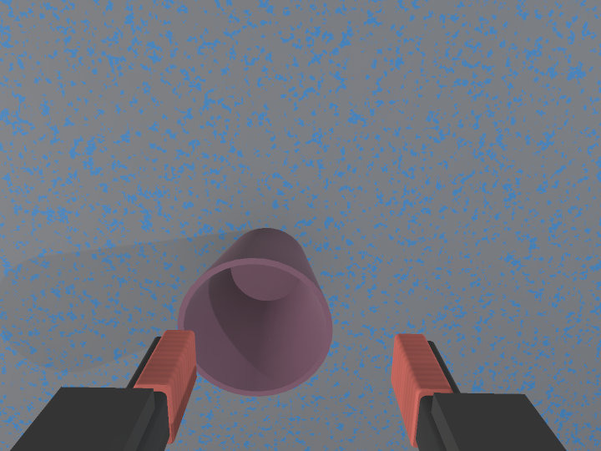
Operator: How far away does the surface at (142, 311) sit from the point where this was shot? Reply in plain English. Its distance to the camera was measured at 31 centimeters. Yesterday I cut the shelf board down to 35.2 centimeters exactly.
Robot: It's 31 centimeters, as stated.
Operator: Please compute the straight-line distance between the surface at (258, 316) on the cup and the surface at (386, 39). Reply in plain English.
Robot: Straight line: 18.2 centimeters.
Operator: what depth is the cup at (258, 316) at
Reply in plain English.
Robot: 28.7 centimeters.
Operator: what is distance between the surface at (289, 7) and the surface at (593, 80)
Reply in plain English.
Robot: 18.2 centimeters
